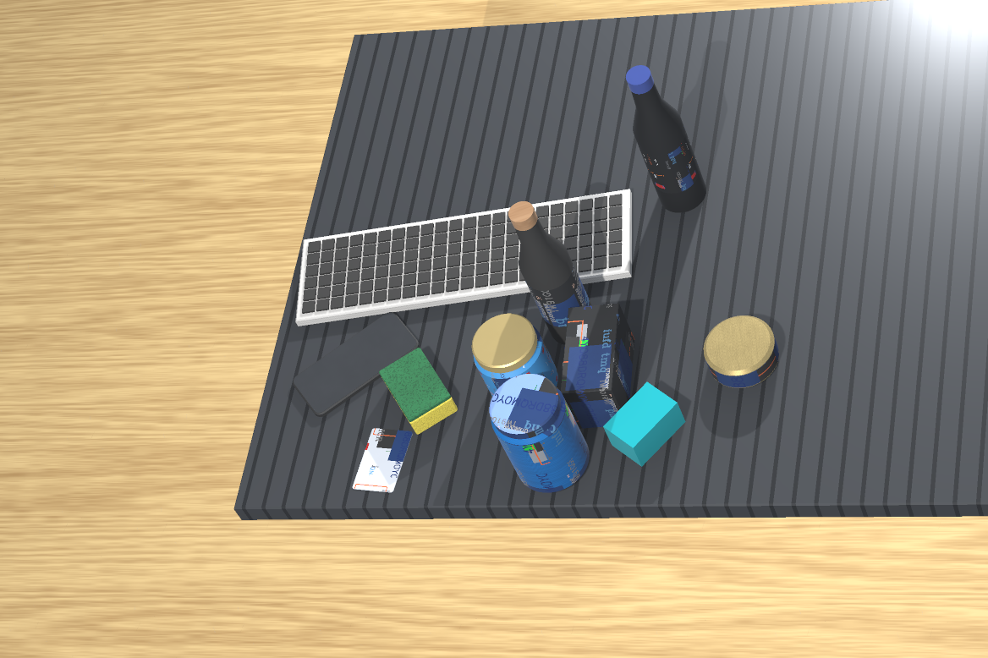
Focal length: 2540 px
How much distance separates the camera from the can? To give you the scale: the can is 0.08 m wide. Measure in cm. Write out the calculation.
Actual size: about 8.0 cm (as stated)
Edges: (707, 365), (774, 338)
Size in the image = sqrt((774 - 707)^2 + (365 - 338)^2) = 72 px
Depth = focal length * actual size / size in the image = 2540 * 8.0 / 72 = 282.2 cm
